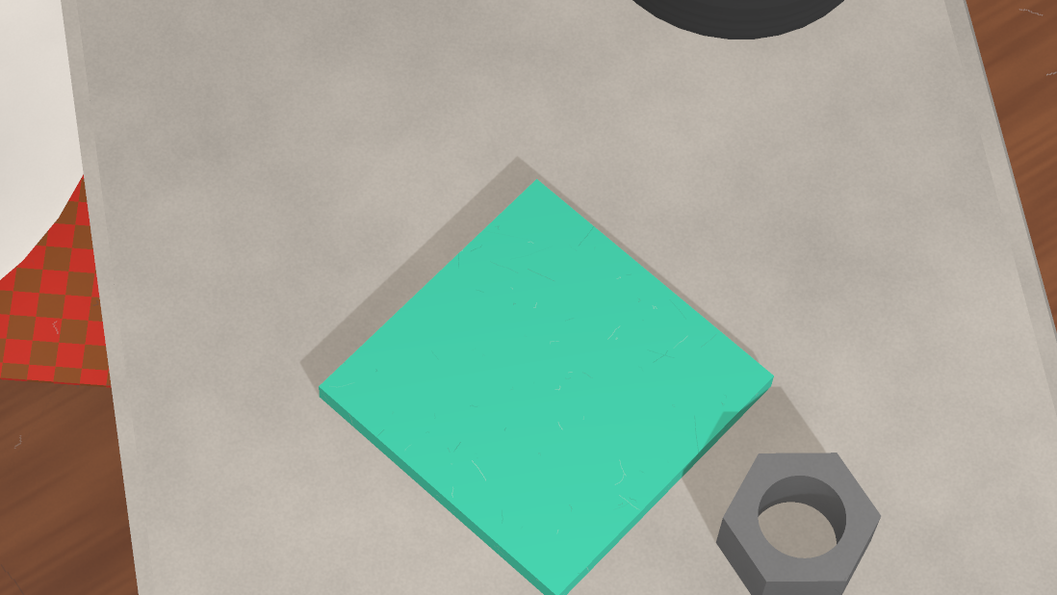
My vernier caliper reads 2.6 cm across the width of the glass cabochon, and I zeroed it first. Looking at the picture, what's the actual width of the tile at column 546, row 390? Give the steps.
Depth ≈ 70.9 cm
Opposite edges: (428, 282), (667, 492)
Size in the image = sqrt((667 - 428)^2 + (492 - 282)^2) = 318 px
Focal length ≈ 2940 px
True size = depth * size in the image / focal length = 70.9 * 318 / 2940 = 7.7 cm
